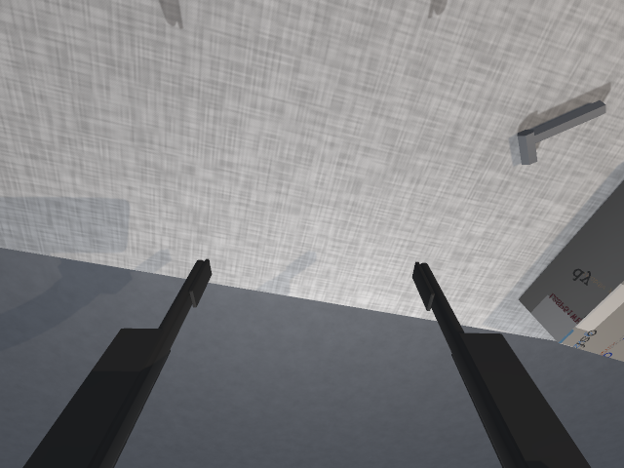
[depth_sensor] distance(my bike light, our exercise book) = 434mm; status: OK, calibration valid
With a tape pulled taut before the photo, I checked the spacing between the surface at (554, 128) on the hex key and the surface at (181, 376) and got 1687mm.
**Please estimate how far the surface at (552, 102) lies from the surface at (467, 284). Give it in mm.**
137

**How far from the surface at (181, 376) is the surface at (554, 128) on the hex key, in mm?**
1687

